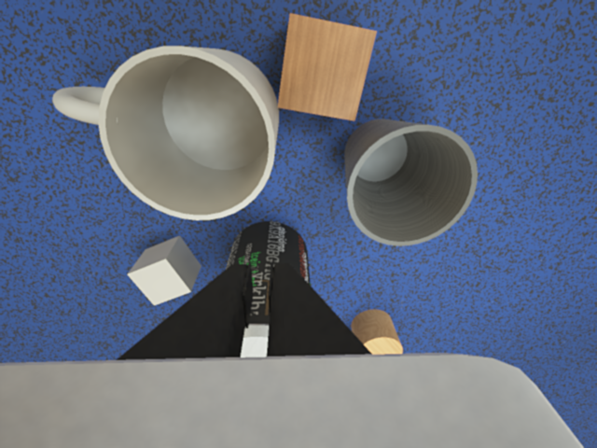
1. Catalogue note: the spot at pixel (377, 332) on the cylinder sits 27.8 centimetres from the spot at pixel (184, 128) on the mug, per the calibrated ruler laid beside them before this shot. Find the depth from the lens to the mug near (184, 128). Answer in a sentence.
The distance between the lens and the mug near (184, 128) is 26.1 centimetres.
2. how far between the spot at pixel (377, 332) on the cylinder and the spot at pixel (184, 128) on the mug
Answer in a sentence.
As the crow flies, the spot at pixel (377, 332) on the cylinder to the spot at pixel (184, 128) on the mug is 27.8 centimetres.
